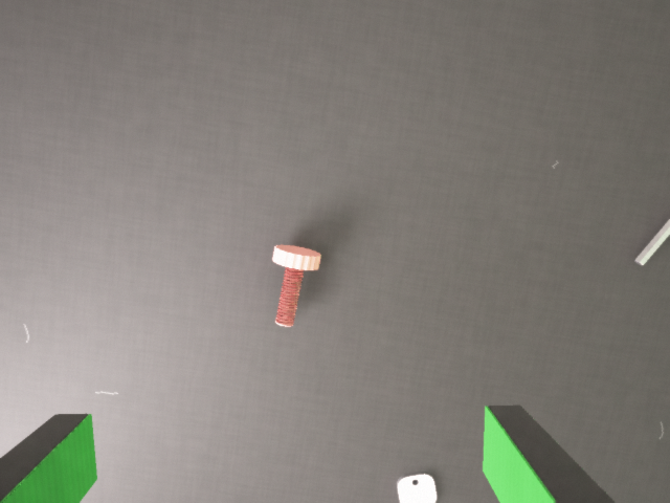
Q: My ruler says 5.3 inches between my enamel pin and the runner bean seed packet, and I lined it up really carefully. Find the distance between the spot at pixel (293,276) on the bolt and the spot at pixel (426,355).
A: 3.5 inches.
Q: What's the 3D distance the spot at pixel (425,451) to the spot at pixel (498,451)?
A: 6.9 inches.
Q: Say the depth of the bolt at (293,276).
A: 9.7 inches.
